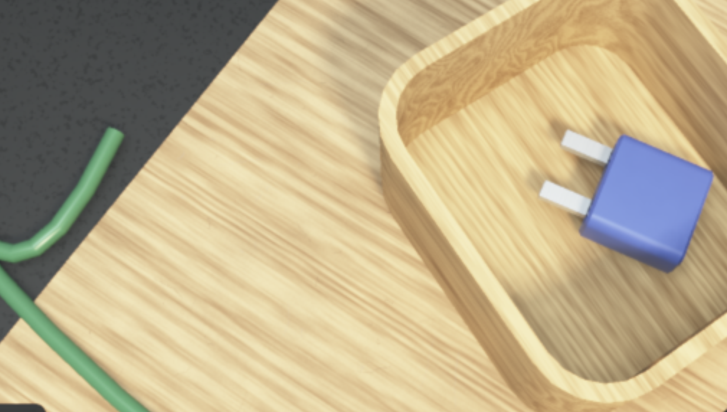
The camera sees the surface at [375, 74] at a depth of 0.385 metres.
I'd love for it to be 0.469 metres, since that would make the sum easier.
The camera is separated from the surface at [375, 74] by 0.385 metres.
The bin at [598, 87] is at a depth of 0.377 metres.
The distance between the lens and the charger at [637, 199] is 0.342 metres.
